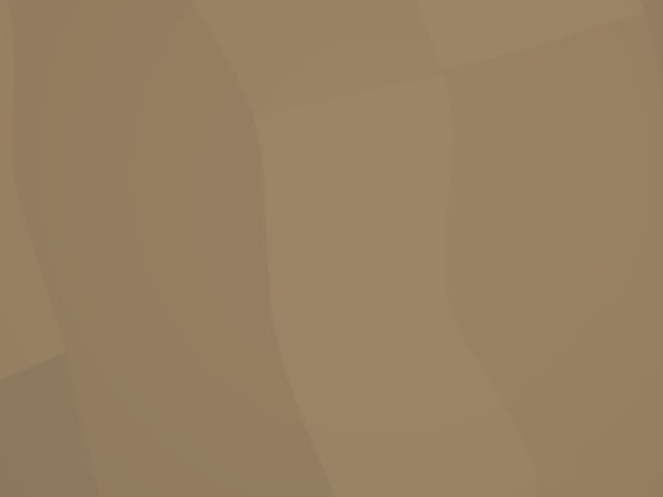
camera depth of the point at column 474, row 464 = 0.15 metres
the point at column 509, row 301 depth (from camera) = 0.15 metres
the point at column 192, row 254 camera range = 0.15 metres
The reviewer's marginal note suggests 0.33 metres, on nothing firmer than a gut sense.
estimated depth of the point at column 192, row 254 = 0.15 metres
